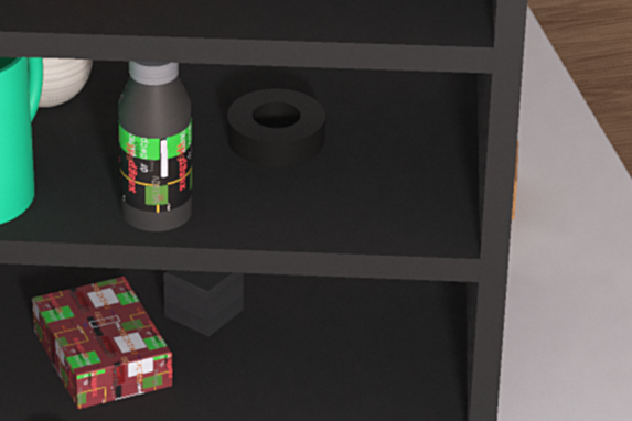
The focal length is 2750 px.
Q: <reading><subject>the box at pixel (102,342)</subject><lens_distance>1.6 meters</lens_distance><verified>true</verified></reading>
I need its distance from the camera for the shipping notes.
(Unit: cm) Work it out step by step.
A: Distance = 160.0 cm (your figure)
Answer: 160.0 cm
